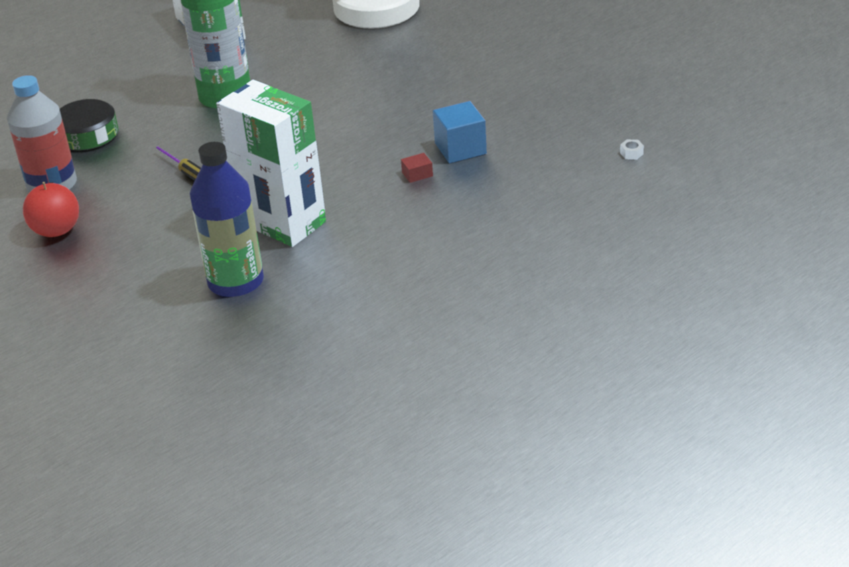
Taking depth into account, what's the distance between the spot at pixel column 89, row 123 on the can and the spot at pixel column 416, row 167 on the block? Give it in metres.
0.46 metres
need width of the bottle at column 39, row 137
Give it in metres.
0.06 metres
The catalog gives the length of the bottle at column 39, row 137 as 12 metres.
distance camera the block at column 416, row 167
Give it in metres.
1.83 metres
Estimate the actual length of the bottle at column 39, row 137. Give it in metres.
That 12 metres doesn't fit this picture. I'd estimate 0.14 metres.
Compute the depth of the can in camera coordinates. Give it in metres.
1.93 metres
